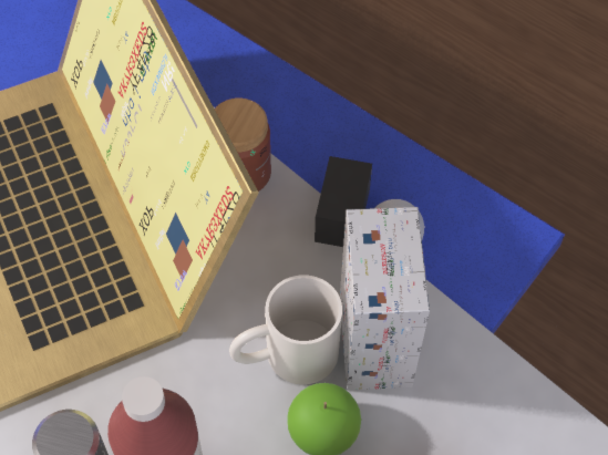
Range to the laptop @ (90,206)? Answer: around 46.4 inches
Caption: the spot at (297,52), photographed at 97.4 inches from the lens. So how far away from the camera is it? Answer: 97.4 inches
